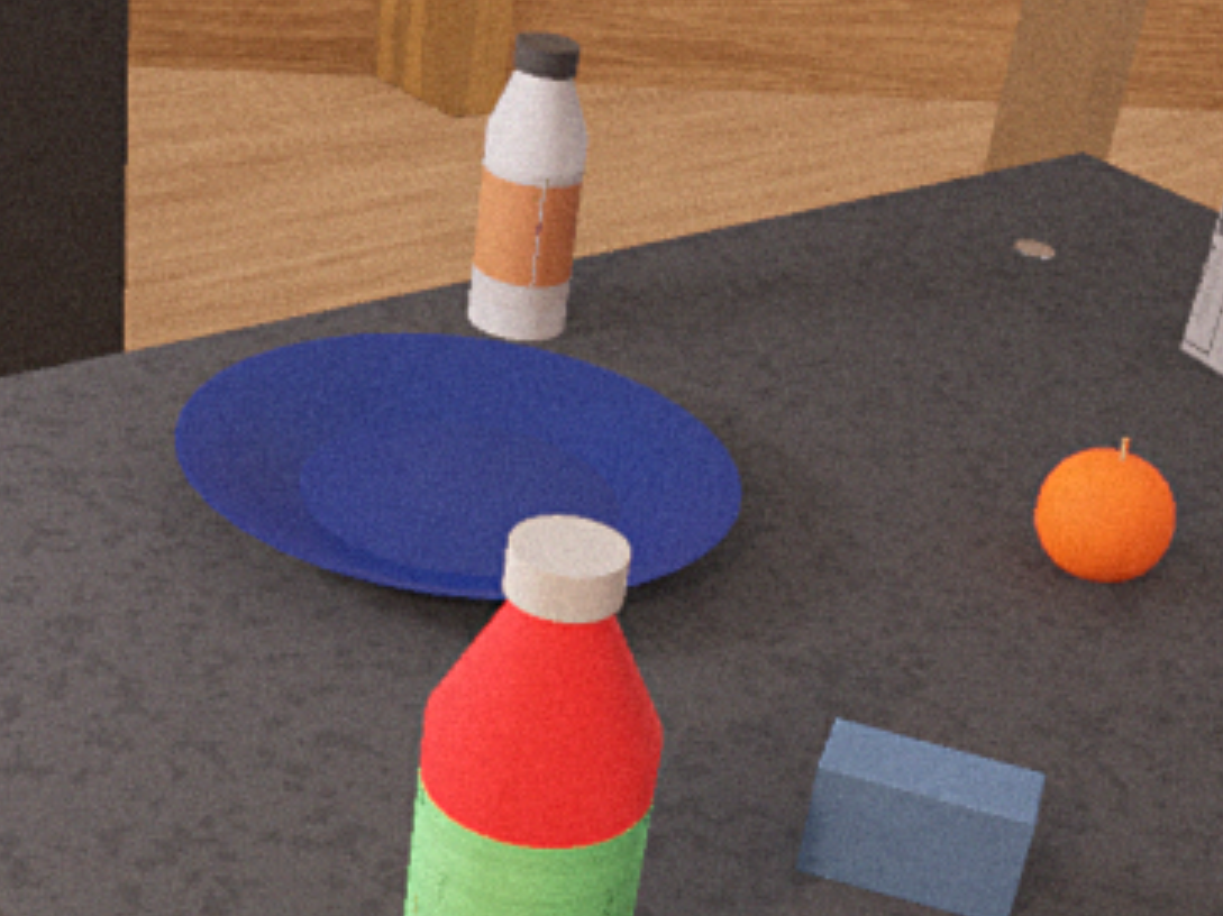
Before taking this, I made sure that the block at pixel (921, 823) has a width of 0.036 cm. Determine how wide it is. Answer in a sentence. 0.036 cm can't be right. It looks like about 7.2 cm.
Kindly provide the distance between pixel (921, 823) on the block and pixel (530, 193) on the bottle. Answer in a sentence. It comes to 44 cm.
